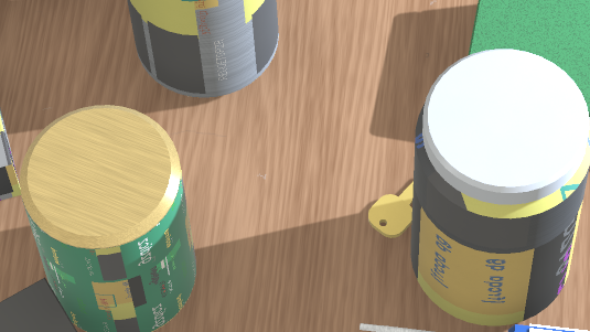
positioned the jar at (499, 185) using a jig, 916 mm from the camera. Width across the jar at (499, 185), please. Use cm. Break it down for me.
Depth = 91.6 cm, as given
Edge pixels: (414, 171), (582, 203)
Apparent size = sqrt((582 - 414)^2 + (203 - 171)^2) = 171 px
Focal length ≈ 2000 px
Real size = depth * apparent size / focal length = 91.6 * 171 / 2000 = 7.8 cm
